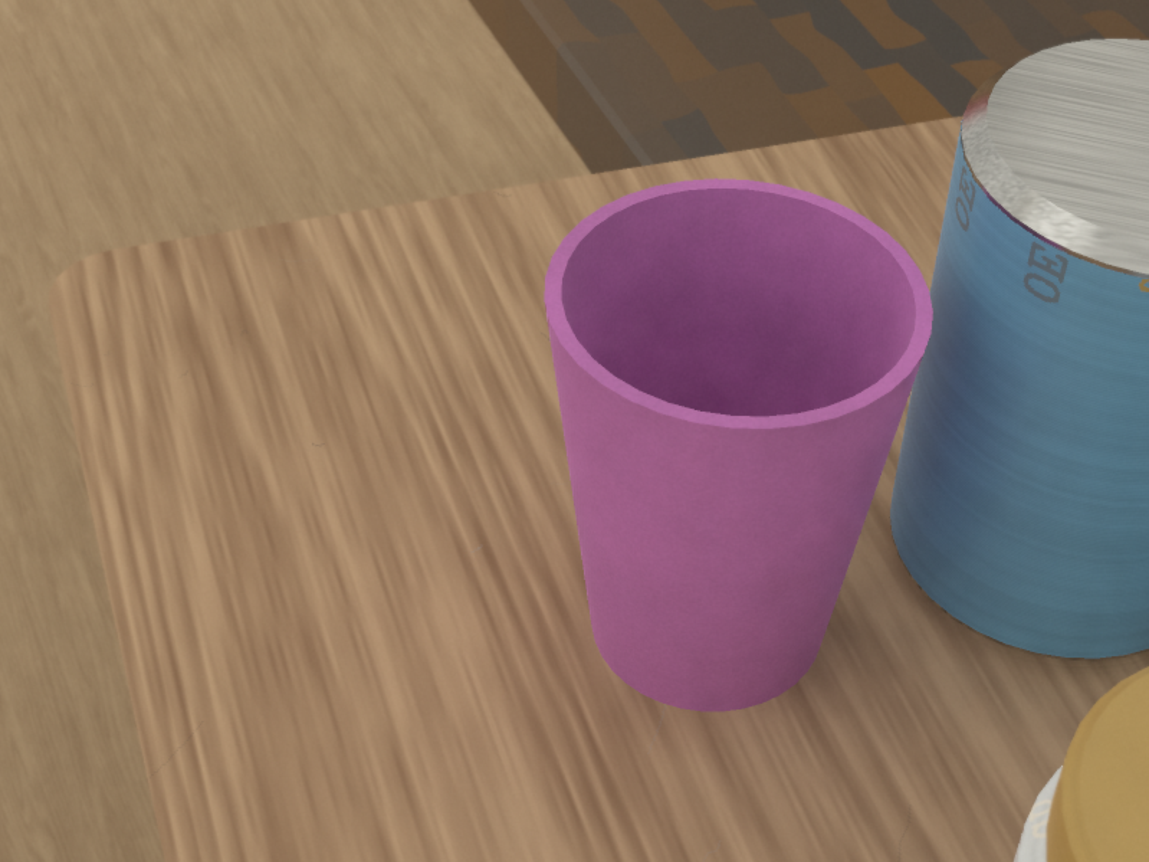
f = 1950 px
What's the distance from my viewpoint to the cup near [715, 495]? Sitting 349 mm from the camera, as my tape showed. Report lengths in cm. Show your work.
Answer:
Depth ≈ 34.9 cm (your figure)
There's nothing to calculate: the depth is 34.9 cm.
